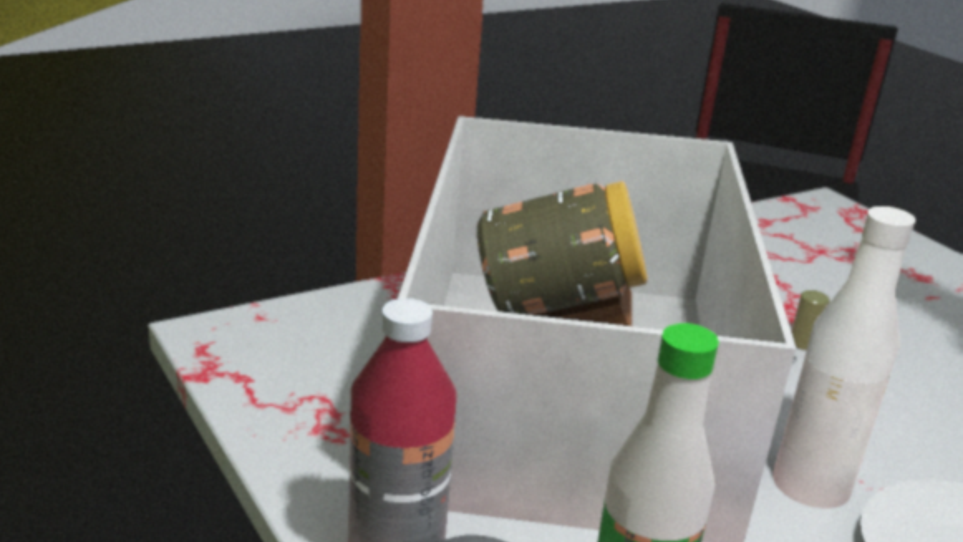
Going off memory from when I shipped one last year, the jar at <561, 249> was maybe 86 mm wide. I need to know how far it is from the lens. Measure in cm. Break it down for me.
Physical size: about 11.2 cm
Edges: (482, 270), (636, 231)
Apparent size = sqrt((636 - 482)^2 + (270 - 231)^2) = 159 px
Focal length: about 1070 px
Depth = focal length * physical size / apparent size = 1070 * 11.2 / 159 = 75.4 cm
